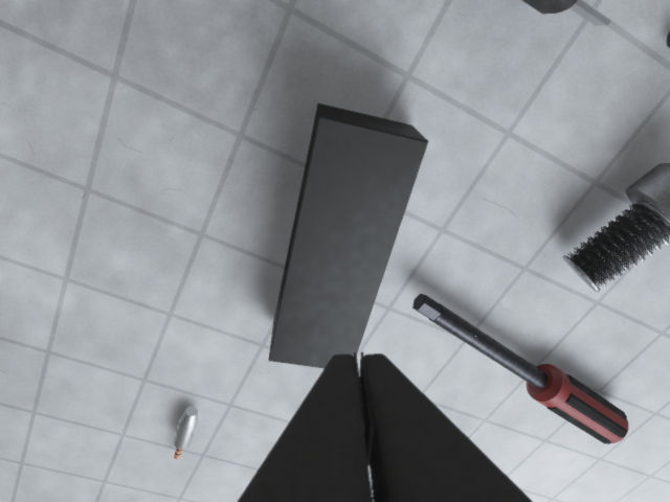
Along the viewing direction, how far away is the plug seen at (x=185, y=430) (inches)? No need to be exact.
8
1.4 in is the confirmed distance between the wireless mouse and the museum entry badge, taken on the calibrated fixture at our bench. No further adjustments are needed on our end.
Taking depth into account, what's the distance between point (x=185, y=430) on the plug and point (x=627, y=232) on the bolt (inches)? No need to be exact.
9
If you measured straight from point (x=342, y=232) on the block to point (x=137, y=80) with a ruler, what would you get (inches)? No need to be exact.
3
